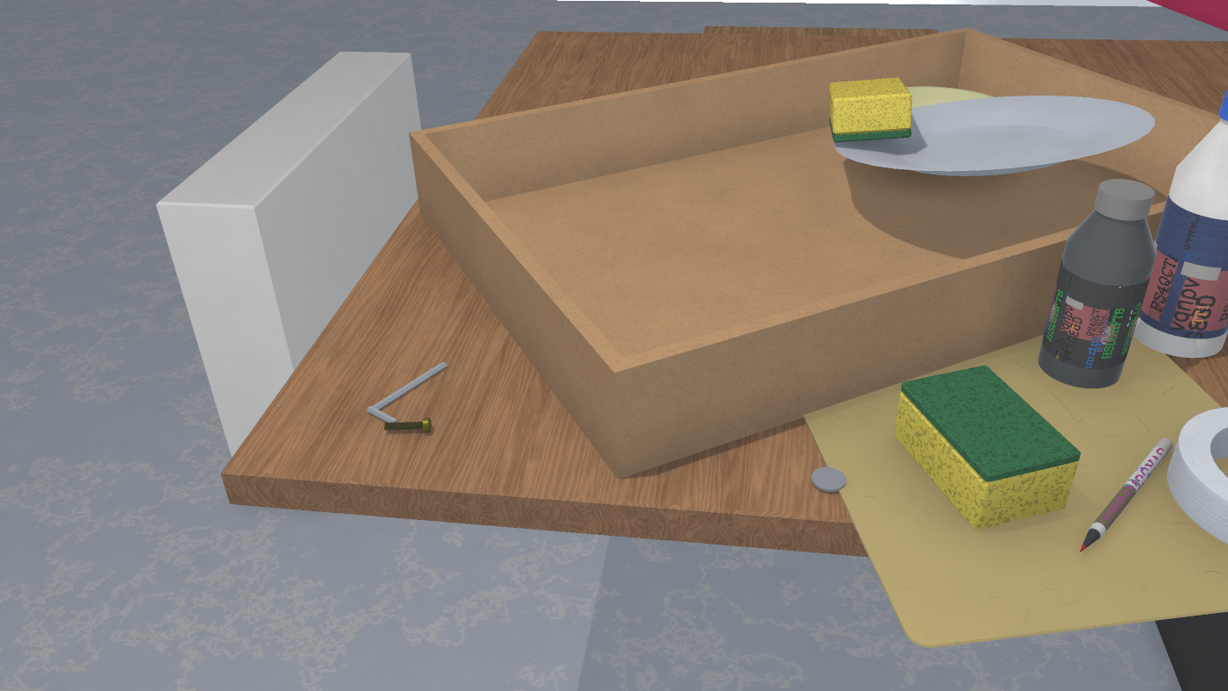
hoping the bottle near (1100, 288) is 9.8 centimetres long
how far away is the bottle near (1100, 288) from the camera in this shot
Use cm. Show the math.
Physical span ≈ 13.1 cm
Endpoints: (1072, 385), (1130, 181)
Apparent span = sqrt((1130 - 1072)^2 + (385 - 181)^2) = 212 px
Focal length ≈ 1010 px
Depth = focal length * physical span / apparent span = 1010 * 13.1 / 212 = 62.4 cm
